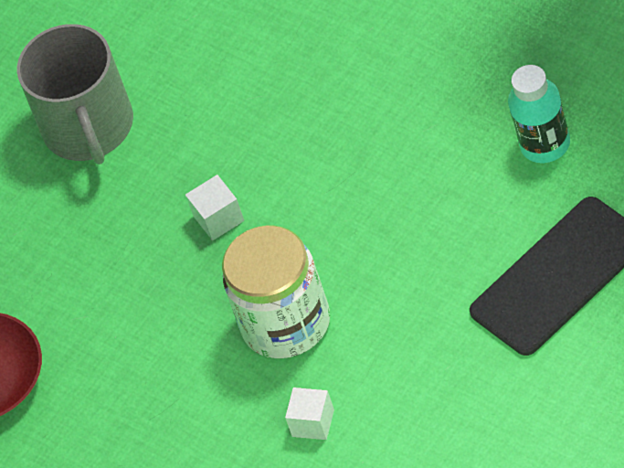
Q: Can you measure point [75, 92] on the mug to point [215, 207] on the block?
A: approximately 0.22 m
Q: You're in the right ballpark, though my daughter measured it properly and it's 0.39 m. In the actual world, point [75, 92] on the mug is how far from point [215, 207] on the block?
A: 0.39 m
